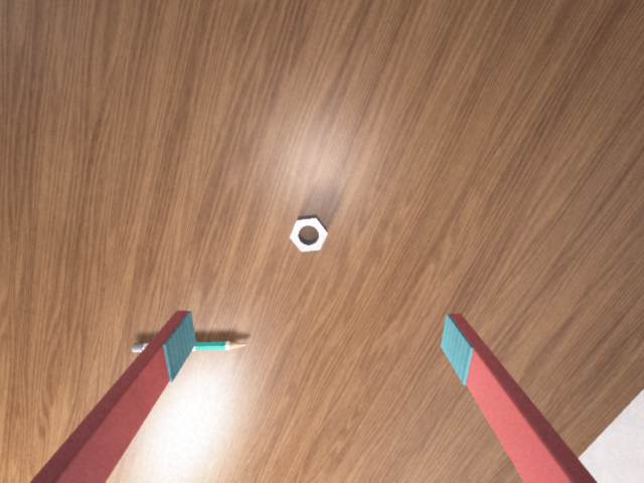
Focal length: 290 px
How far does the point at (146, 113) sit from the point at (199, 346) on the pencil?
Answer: 24.8cm
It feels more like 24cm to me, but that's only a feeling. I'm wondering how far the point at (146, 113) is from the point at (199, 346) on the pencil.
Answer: 24.8cm
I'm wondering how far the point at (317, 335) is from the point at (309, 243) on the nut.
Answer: 11.9cm
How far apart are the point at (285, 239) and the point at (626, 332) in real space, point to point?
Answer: 41.3cm
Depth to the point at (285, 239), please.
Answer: 30.6cm
